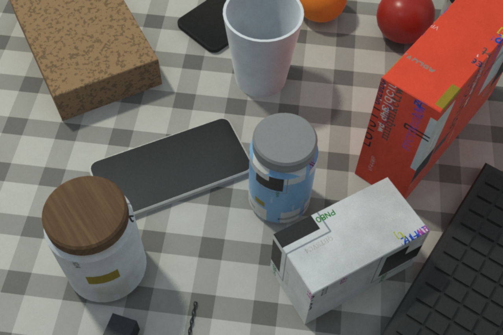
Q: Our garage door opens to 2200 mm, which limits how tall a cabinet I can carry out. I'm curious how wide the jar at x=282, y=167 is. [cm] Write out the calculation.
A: Depth: about 58.5 cm
Edges: (249, 167), (315, 168)
Span in the image = sqrt((315 - 249)^2 + (168 - 167)^2) = 66 px
Focal length: about 650 px
Physical span = depth * span in the image / focal length = 58.5 * 66 / 650 = 5.9 cm
